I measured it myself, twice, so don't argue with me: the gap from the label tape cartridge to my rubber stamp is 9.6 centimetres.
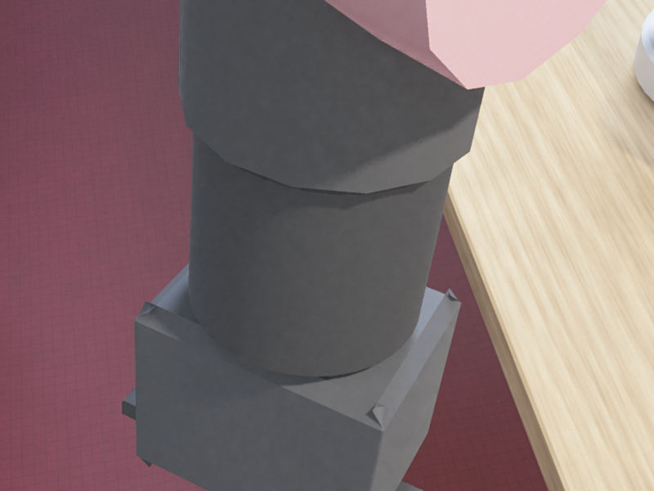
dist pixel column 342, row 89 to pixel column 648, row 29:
66.3 centimetres
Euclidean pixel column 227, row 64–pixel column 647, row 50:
65 centimetres
